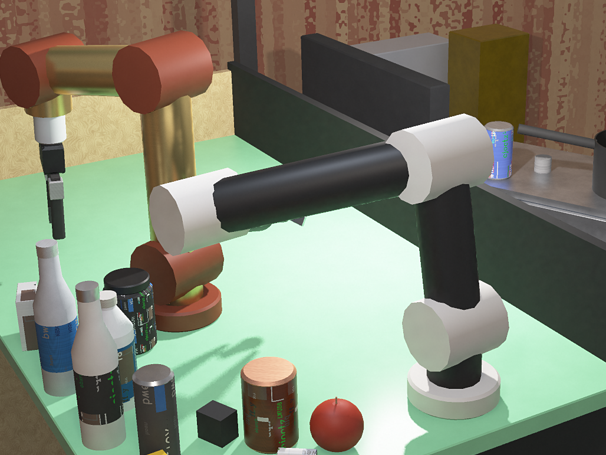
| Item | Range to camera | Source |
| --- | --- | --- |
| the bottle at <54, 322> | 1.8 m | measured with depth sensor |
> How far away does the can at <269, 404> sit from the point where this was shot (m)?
Depth: 1.65 m.
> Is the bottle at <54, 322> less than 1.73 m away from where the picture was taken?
No
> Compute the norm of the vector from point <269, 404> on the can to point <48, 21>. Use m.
3.68 m
